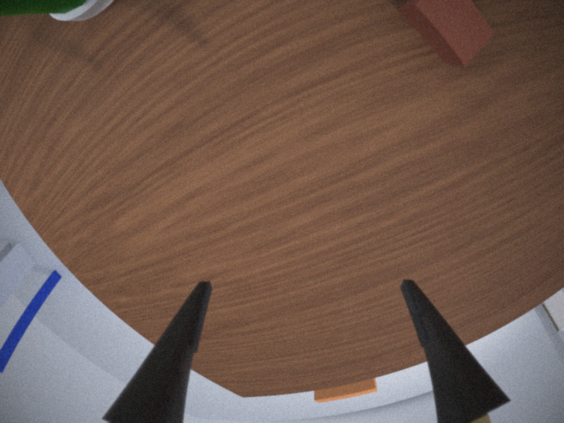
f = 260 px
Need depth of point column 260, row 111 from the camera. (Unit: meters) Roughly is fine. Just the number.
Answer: 0.17
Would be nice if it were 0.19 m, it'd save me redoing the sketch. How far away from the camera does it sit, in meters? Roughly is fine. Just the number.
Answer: 0.17
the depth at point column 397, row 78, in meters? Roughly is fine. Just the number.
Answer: 0.15
